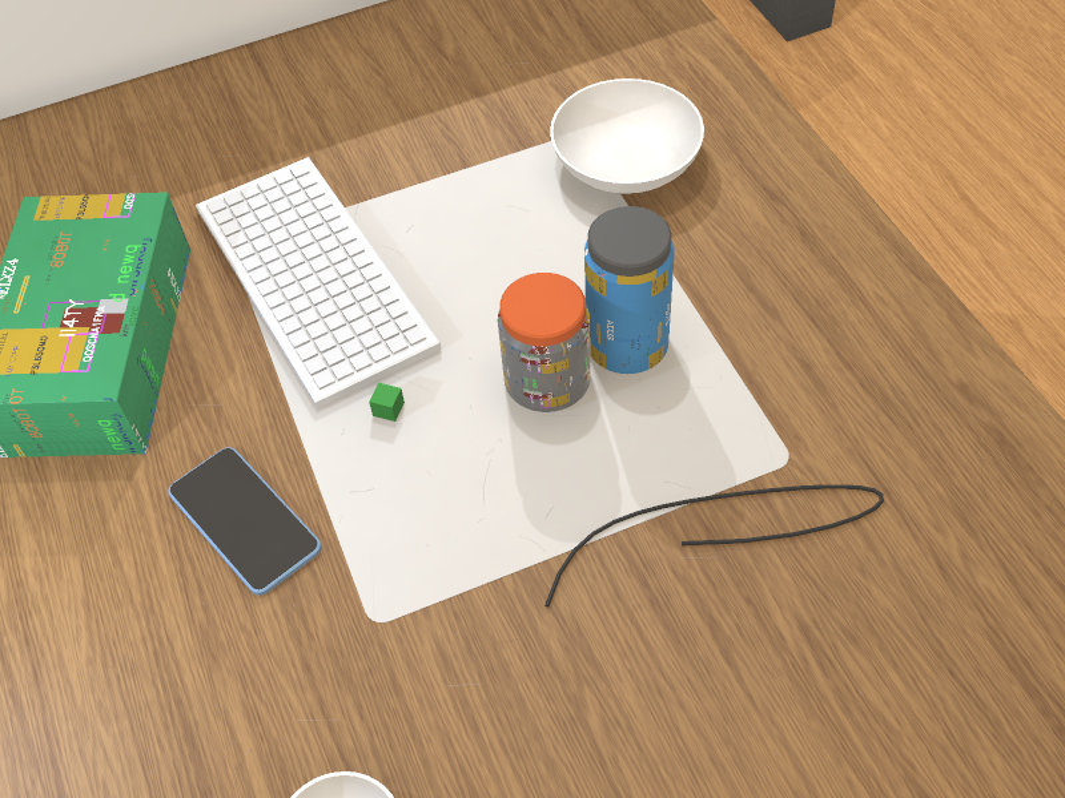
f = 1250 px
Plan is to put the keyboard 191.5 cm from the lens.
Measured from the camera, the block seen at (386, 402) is 112.7 cm away.
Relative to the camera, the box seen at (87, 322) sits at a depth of 112 cm.
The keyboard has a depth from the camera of 122.4 cm.
